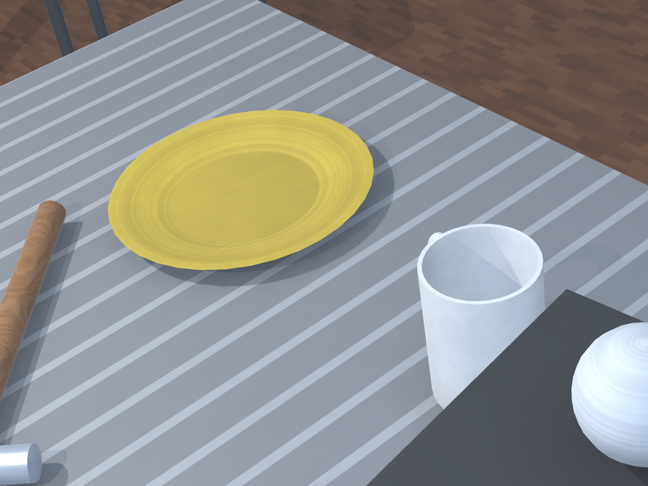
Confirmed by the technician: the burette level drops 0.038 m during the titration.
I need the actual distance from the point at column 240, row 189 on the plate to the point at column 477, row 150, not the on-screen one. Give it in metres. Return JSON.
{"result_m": 0.212}
